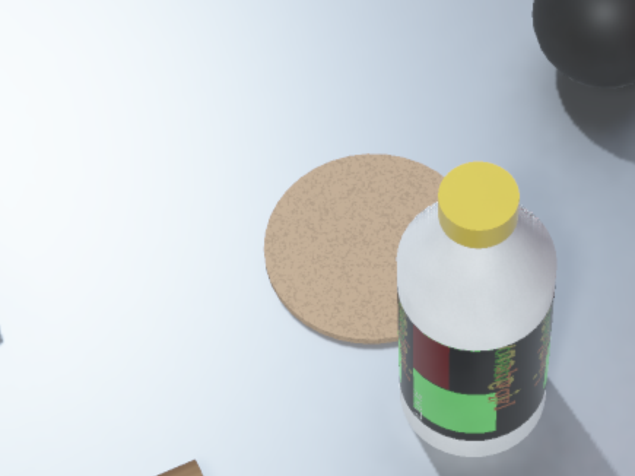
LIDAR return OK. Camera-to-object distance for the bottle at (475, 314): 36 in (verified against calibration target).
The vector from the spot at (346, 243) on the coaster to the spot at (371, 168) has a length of 1.6 in.
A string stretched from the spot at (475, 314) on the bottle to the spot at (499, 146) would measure 7.4 in.
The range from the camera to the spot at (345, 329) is 40.9 in.
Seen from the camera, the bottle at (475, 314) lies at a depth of 36 in.
